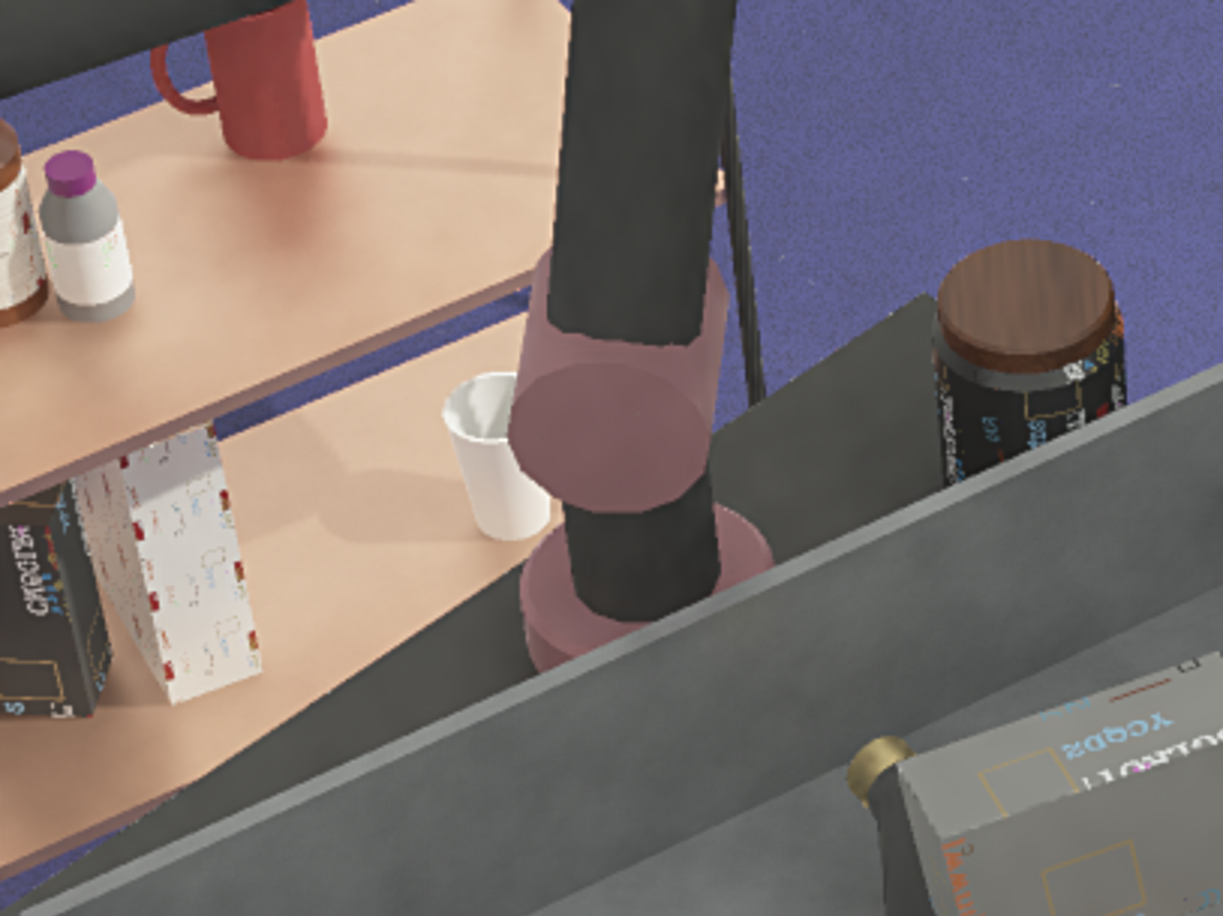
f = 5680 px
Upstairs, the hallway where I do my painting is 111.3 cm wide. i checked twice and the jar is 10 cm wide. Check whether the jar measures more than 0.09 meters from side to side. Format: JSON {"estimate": true}
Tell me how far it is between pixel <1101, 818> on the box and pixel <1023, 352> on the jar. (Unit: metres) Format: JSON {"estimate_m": 0.41}
